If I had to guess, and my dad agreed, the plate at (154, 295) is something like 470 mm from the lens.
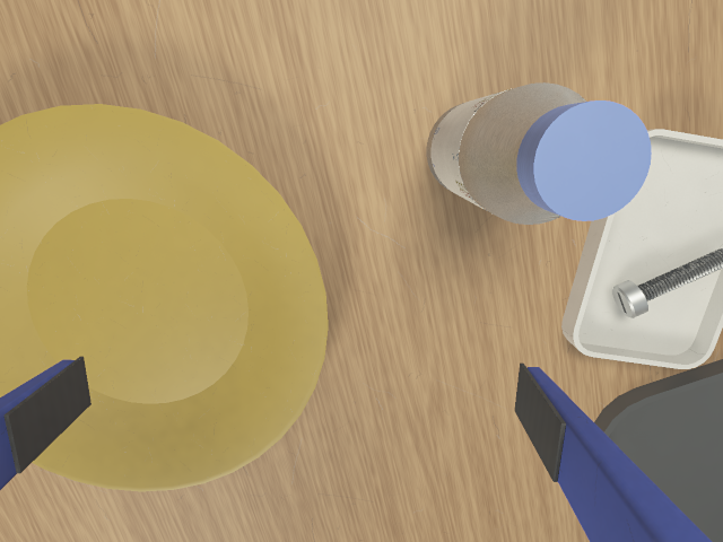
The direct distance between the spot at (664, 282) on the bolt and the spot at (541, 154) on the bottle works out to 173 mm.
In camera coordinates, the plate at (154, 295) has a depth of 256 mm.
